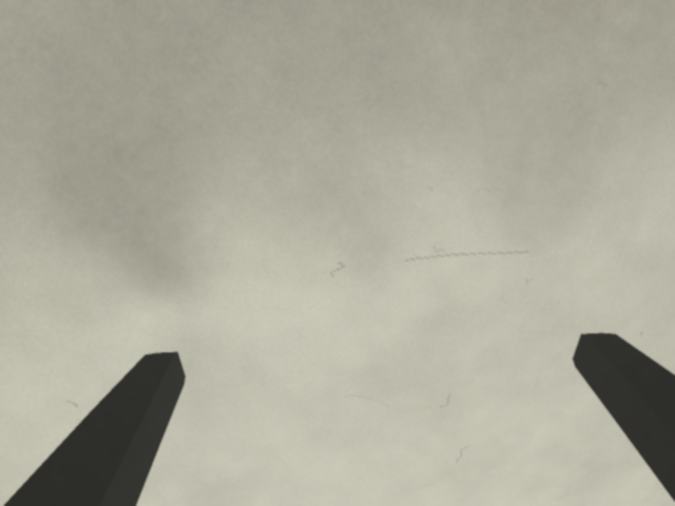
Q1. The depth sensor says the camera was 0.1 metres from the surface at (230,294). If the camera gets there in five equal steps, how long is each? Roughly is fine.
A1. 0.02 metres

